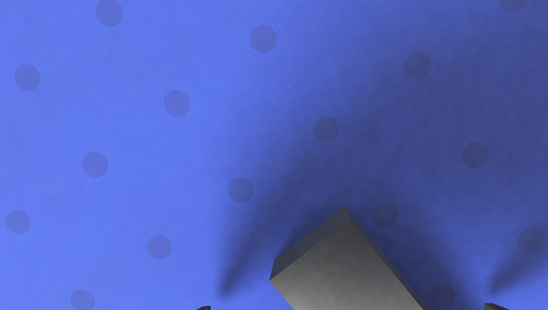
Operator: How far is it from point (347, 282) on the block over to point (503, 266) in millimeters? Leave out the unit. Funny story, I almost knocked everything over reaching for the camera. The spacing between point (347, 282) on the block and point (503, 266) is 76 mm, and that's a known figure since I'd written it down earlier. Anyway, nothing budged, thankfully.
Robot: 76
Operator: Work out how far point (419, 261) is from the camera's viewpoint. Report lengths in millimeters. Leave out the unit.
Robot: 184
